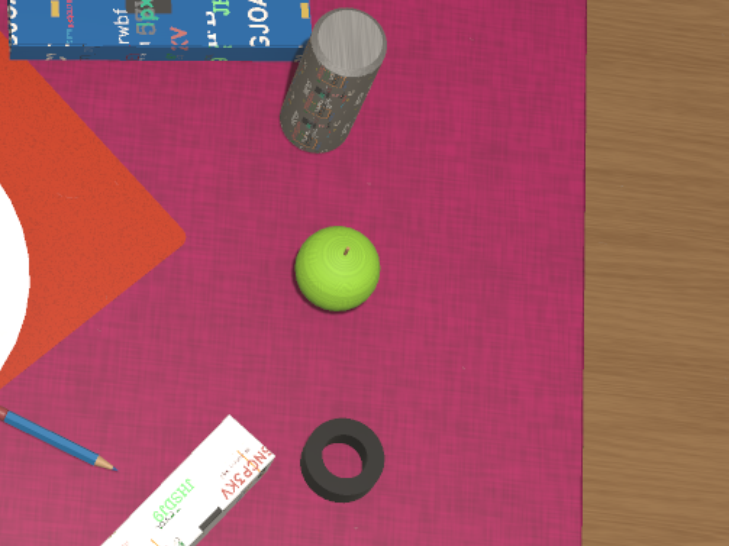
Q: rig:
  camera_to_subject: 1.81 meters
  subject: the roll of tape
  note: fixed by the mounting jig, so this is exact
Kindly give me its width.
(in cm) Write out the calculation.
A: Depth = 181.0 cm (from the question)
Opposite edges: (308, 438), (375, 482)
Span in the image = sqrt((375 - 308)**2 + (482 - 438)**2) = 80 px
Focal length ~ 2600 px
Actual span = depth * span in the image / focal length = 181.0 * 80 / 2600 = 5.6 cm
